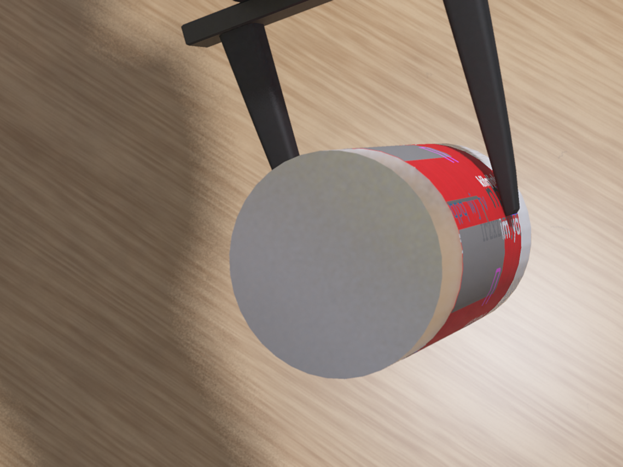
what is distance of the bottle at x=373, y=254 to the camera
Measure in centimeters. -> 28.4 cm
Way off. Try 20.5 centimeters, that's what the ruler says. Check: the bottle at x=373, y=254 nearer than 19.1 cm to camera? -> no
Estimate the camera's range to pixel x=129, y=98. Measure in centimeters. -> 45 cm
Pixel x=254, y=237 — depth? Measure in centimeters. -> 21.3 cm
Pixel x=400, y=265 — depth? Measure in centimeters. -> 20.3 cm
